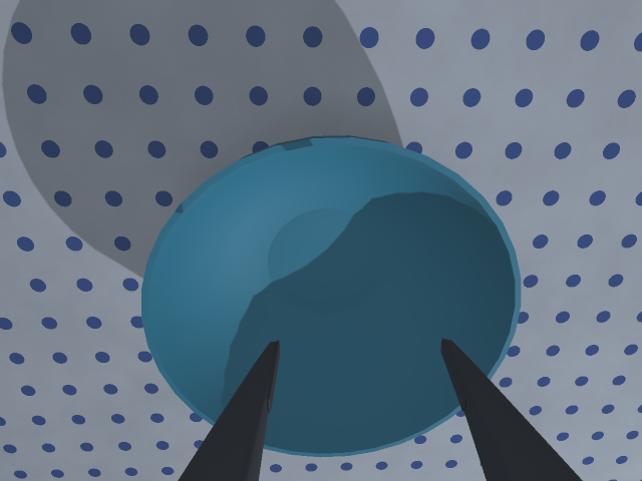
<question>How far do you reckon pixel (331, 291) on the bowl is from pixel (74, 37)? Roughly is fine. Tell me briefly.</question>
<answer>Straight line: 20 centimeters.</answer>
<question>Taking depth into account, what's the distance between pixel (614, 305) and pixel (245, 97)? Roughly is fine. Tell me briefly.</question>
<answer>Approximately 28 centimeters.</answer>
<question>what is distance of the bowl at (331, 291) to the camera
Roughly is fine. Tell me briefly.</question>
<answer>29 centimeters.</answer>
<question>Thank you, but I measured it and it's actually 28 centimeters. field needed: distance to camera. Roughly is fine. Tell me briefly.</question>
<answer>Using the given value, 28 centimeters.</answer>
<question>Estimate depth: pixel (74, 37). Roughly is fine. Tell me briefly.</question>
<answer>22 centimeters.</answer>
